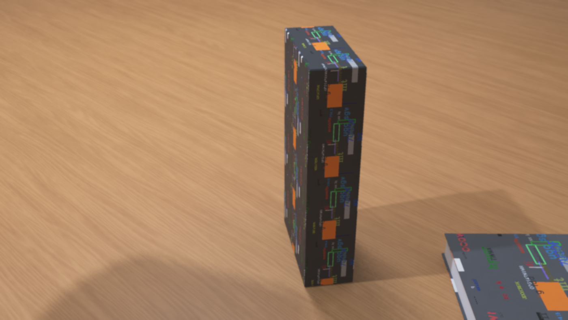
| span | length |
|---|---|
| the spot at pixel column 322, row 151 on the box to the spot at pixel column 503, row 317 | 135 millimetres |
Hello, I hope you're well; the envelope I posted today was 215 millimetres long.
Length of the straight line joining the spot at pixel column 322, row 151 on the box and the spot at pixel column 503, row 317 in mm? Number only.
135

